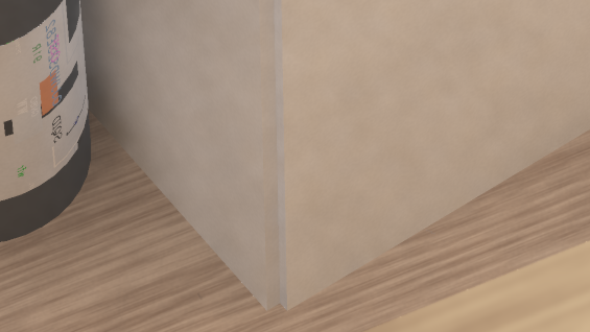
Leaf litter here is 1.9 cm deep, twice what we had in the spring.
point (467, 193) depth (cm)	91.3
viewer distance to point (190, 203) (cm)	90.6
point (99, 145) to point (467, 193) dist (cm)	8.3
